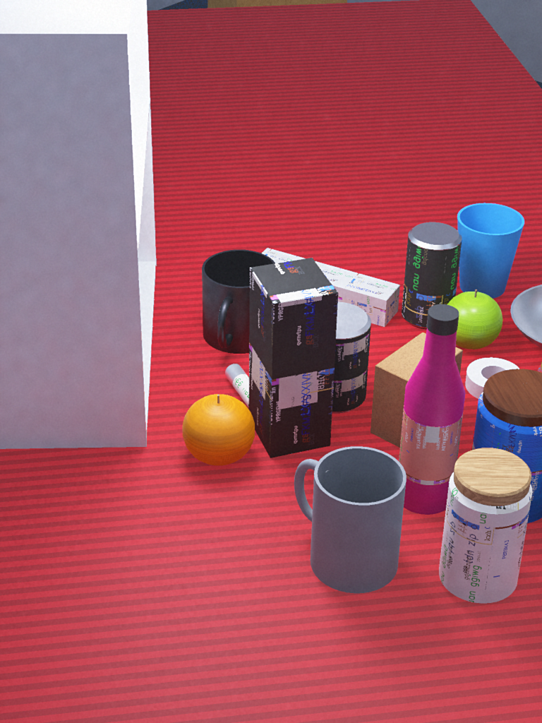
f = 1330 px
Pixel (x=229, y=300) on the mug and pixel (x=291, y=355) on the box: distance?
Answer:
0.7 feet
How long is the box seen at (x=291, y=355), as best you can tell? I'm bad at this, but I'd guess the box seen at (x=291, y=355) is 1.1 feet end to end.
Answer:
0.7 feet
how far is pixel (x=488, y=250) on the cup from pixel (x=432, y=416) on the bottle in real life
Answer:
1.4 feet
